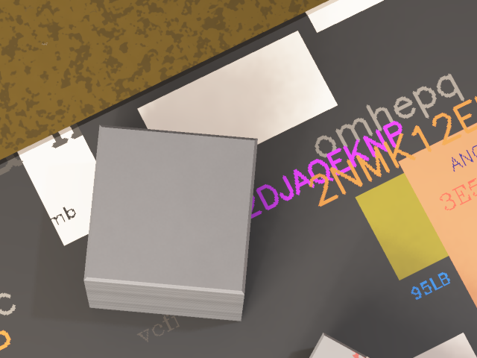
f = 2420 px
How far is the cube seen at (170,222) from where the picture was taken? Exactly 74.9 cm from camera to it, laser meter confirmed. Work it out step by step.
Depth ~ 74.9 cm (as stated)
So the depth is 74.9 cm.
